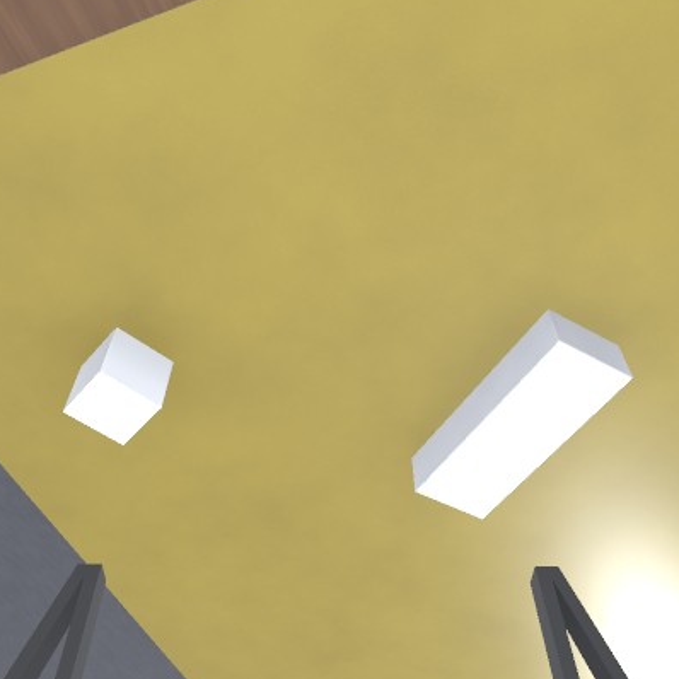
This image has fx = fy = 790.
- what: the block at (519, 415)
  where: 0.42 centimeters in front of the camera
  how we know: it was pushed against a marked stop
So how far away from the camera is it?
Roughly 34.4 centimeters. The 0.42 centimeters figure must have the wrong number or unit.
